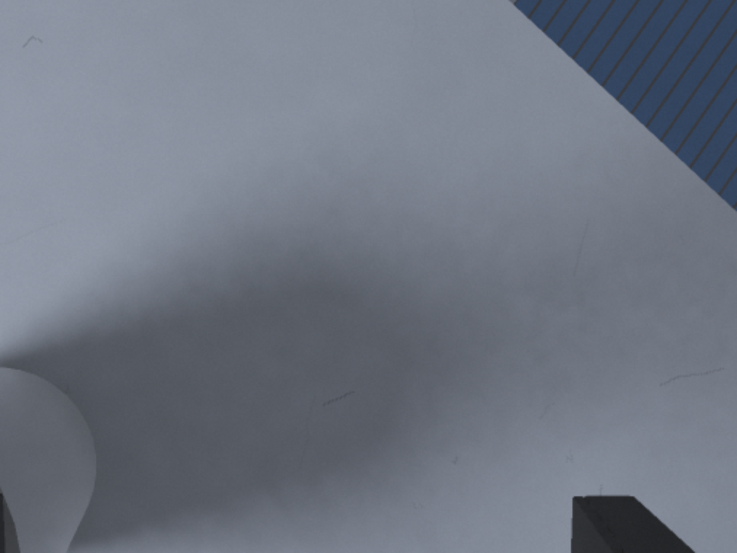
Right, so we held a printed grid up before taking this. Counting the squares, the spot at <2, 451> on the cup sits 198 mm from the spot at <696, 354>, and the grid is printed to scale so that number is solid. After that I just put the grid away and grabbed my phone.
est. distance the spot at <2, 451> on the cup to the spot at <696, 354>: 198 mm.
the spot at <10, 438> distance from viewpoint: 171 mm.
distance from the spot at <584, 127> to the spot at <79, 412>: 174 mm.
